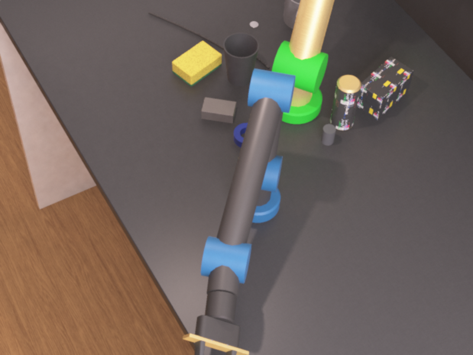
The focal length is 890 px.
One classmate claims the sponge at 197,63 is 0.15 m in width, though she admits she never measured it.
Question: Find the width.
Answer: 0.07 m

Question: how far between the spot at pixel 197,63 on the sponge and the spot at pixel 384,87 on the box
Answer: 0.44 m

